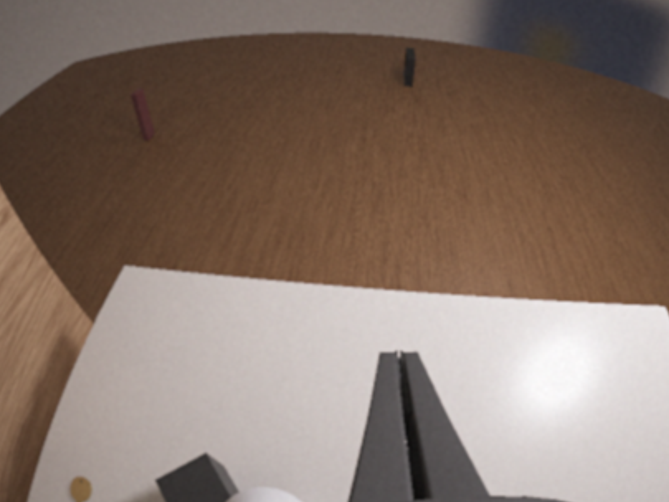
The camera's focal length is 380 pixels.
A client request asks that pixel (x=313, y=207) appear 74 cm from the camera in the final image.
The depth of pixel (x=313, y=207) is 166 cm.
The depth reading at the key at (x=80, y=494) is 27 cm.
